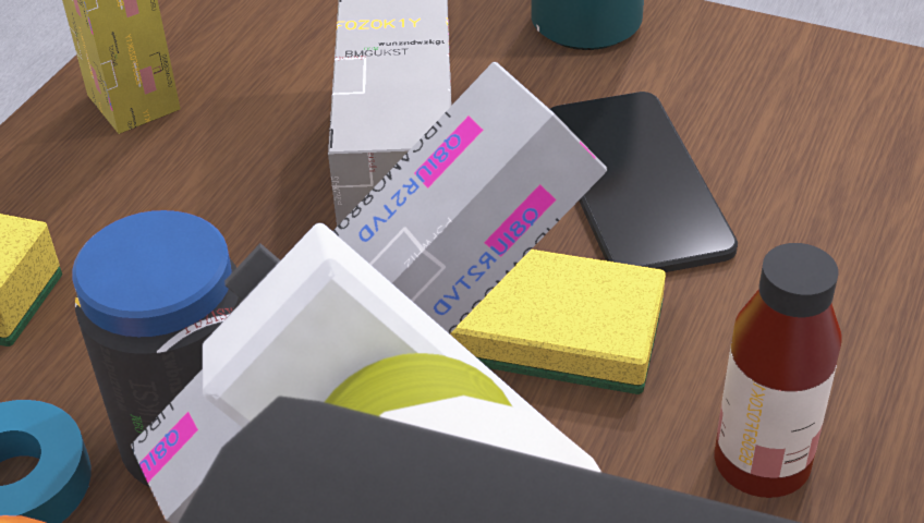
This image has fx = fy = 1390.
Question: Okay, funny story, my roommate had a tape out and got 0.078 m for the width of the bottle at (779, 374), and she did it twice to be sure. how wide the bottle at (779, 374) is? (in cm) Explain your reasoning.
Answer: Real size ≈ 7.8 cm (as stated)
Answer: 7.8 cm
